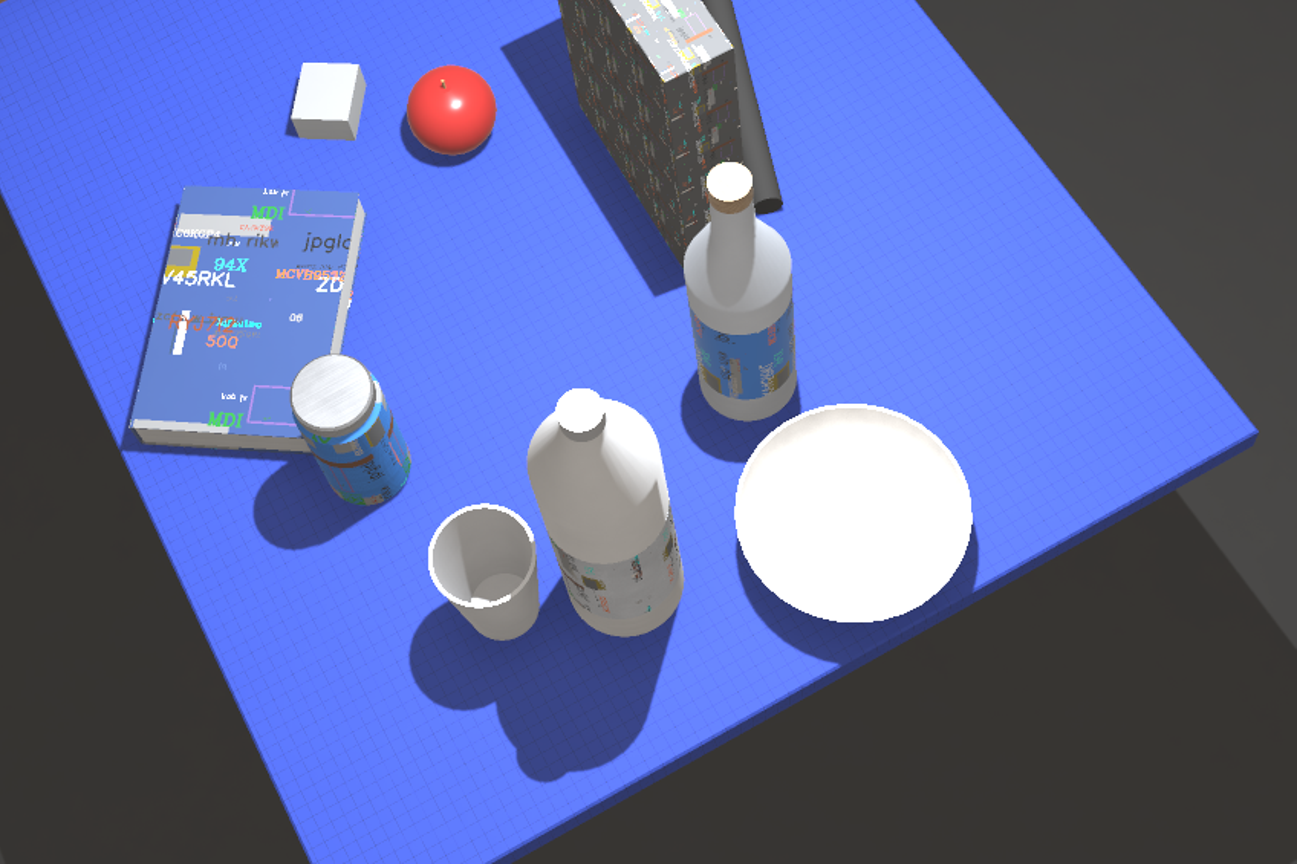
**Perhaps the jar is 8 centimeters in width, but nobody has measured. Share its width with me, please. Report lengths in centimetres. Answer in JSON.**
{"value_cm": 6}

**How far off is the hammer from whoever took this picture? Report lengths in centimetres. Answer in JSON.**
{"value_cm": 177}

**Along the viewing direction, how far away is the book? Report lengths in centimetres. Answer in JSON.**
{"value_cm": 168}

